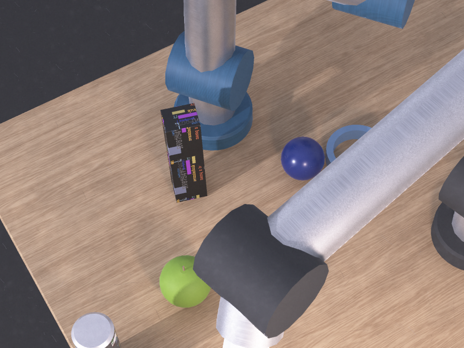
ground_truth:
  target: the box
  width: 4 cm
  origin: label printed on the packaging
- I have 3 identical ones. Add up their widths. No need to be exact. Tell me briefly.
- That comes to 12 cm.
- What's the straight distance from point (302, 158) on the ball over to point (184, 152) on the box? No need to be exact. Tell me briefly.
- I get 15 cm.
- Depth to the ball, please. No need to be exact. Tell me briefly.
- It's 105 cm away.
